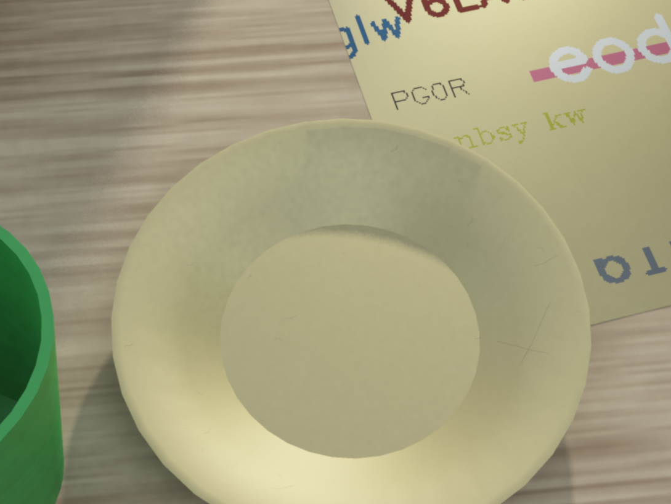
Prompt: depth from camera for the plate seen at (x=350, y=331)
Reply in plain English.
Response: That's 427mm.

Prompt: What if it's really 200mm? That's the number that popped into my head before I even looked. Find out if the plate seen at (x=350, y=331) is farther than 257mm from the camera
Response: Yes.

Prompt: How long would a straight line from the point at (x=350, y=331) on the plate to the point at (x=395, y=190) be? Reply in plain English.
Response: The distance is about 55mm.

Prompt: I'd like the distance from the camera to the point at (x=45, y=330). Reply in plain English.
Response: It's 322mm away.

